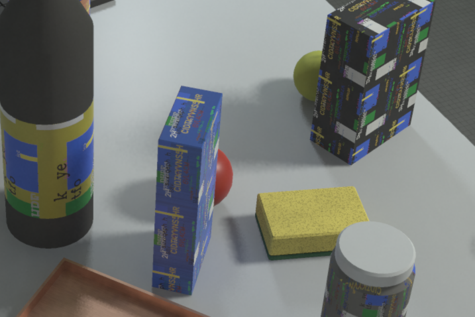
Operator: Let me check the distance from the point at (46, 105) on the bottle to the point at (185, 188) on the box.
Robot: ~144 millimetres
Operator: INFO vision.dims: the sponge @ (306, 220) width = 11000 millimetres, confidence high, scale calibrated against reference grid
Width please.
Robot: That 11000 millimetres doesn't fit this picture. I'd estimate 68 millimetres.
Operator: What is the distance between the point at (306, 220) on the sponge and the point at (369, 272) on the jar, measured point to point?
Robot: ~212 millimetres
